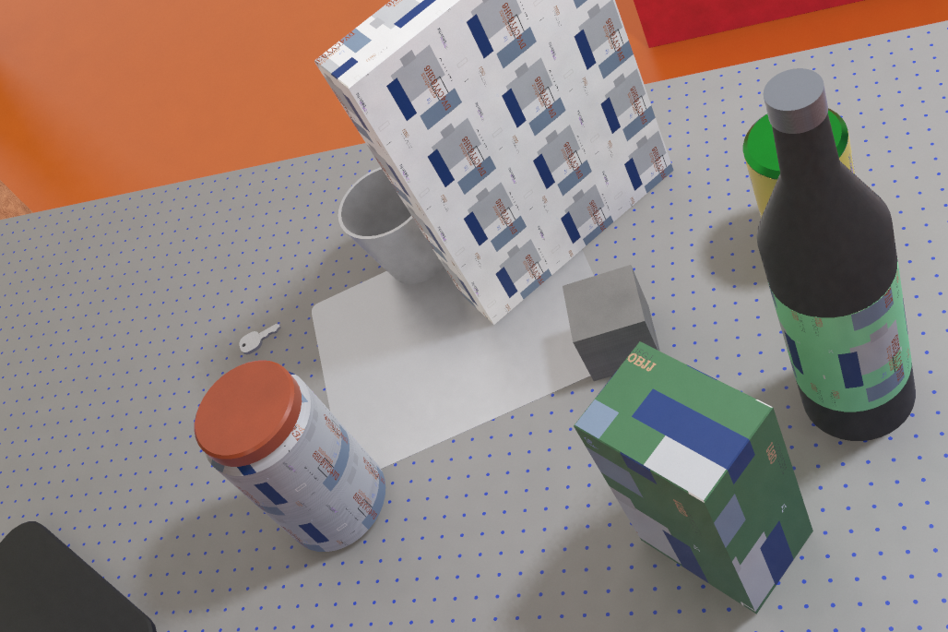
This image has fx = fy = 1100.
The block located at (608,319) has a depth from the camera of 825 mm.
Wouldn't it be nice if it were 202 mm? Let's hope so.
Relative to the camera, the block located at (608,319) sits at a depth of 825 mm.
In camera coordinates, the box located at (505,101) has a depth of 818 mm.
